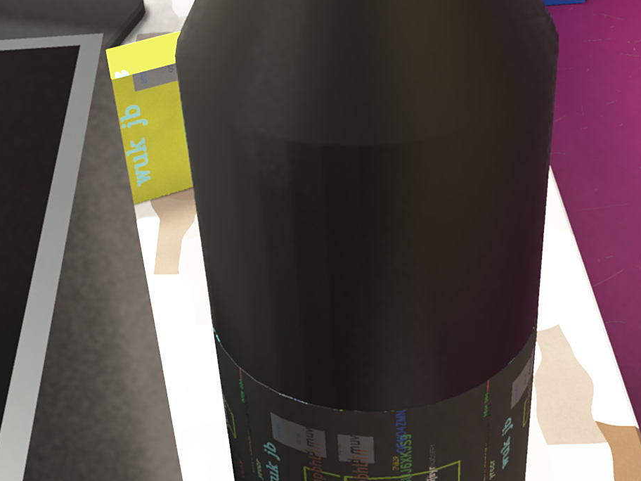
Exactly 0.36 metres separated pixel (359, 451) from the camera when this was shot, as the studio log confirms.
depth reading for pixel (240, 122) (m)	0.3
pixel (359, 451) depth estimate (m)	0.36
